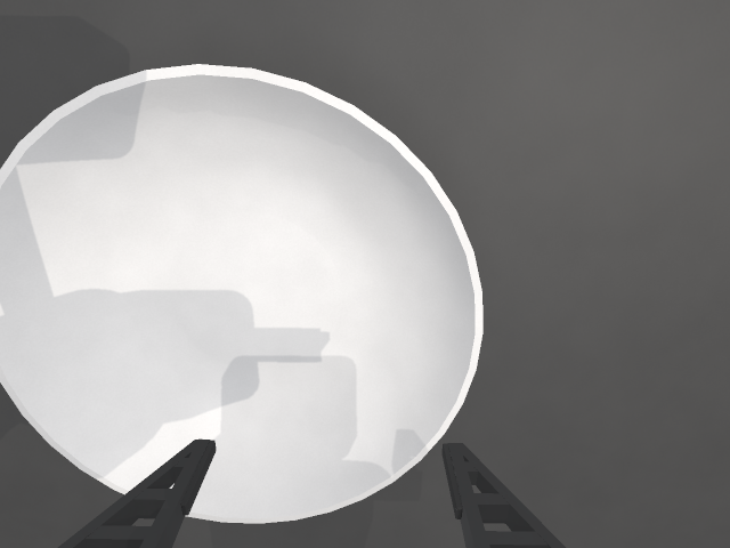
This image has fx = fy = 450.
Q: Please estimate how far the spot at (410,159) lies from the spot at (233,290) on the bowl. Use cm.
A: 10.6
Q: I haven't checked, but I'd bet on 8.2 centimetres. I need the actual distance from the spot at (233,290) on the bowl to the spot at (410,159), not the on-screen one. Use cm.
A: 10.6
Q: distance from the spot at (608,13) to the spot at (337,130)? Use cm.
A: 11.7
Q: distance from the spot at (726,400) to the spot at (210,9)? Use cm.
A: 30.9
